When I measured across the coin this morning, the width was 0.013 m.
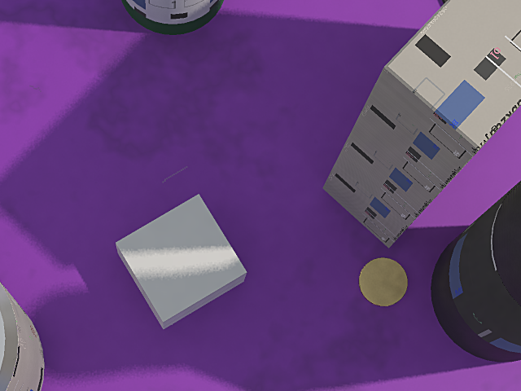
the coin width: 0.013 m.
